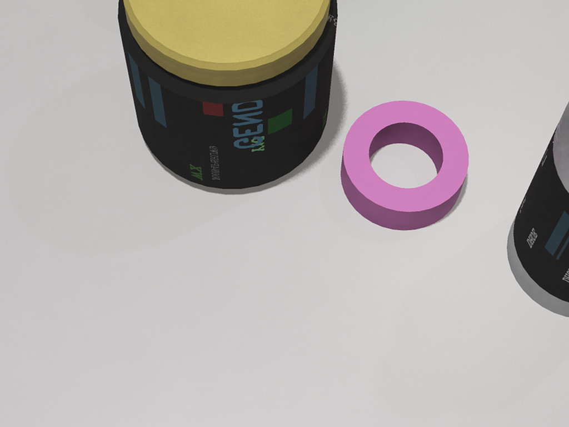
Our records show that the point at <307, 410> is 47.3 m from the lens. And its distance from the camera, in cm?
I think there's been a mix-up: it looks like 47.3 centimetres, not 47.3 m.
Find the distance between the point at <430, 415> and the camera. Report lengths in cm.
The point at <430, 415> sits about 47.3 centimetres away.
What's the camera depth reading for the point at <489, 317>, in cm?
About 49.1 centimetres from the camera.
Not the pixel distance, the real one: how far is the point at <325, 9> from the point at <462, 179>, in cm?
My estimate is 10.4 centimetres.
